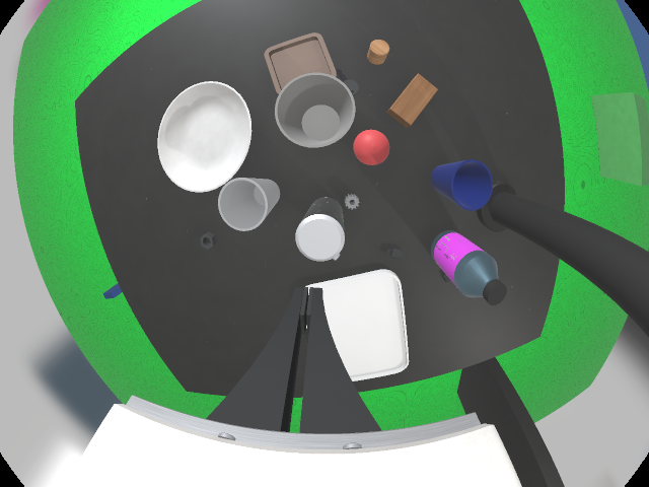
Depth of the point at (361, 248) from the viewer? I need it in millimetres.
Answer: 395
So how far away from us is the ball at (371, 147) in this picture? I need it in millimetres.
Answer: 293
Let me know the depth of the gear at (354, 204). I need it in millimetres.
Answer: 349
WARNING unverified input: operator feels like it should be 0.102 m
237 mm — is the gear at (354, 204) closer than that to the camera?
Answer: No.
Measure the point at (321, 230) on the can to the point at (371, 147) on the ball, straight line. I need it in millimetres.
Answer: 137
